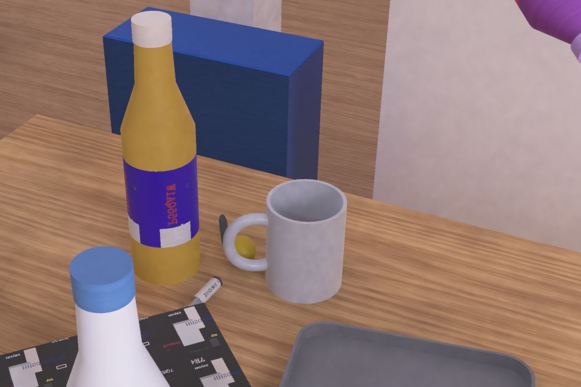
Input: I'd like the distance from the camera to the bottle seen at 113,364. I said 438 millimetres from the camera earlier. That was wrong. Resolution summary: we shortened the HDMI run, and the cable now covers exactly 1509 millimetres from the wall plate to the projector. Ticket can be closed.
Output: 445 millimetres
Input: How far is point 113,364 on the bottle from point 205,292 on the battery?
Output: 315 millimetres
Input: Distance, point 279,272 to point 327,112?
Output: 2304 millimetres
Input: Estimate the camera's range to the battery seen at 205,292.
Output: 759 millimetres
